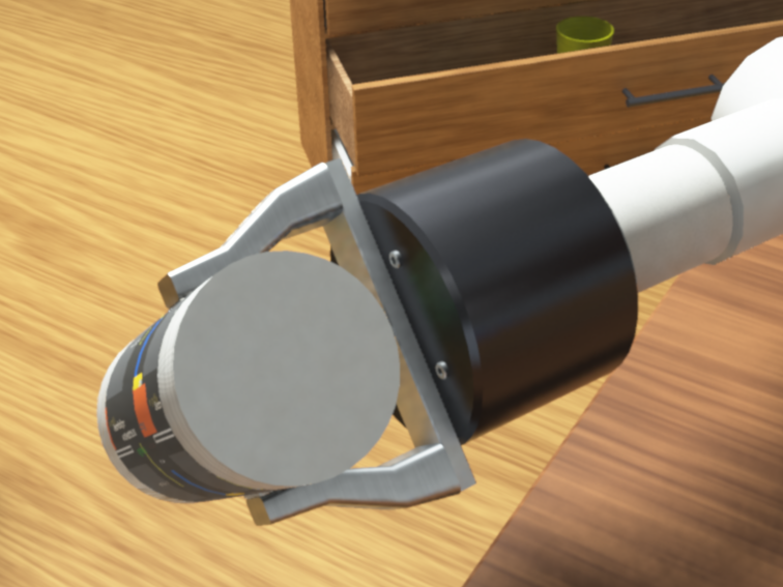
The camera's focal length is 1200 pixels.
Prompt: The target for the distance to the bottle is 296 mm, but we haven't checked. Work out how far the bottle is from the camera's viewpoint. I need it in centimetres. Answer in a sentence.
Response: The bottle sits 26.2 cm from the camera.

